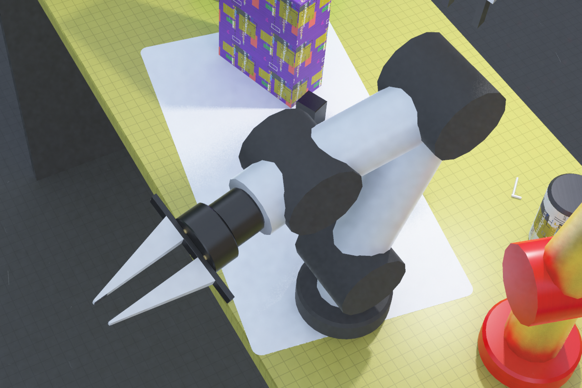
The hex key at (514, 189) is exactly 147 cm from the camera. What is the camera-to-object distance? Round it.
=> 147 cm.
